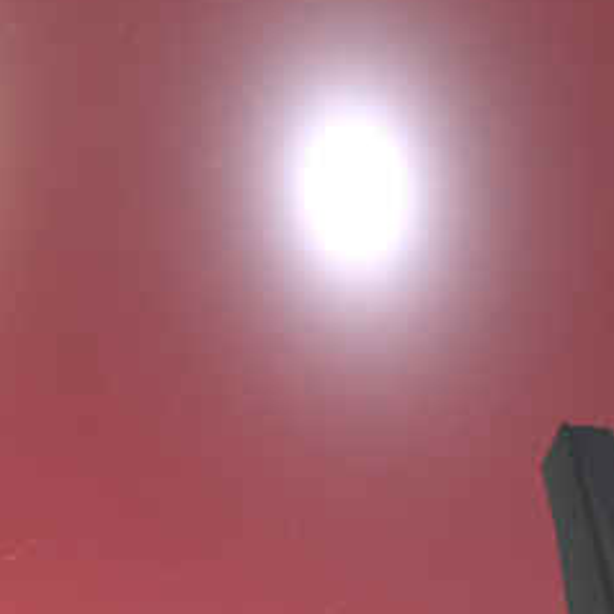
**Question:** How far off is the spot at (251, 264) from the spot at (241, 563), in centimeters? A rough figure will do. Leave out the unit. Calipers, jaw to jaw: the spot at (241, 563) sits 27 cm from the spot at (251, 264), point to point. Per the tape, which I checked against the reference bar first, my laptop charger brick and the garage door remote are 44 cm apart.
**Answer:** 27

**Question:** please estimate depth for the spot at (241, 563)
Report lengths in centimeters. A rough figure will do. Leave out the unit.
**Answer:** 62

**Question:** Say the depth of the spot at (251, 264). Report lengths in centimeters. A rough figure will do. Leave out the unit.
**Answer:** 41

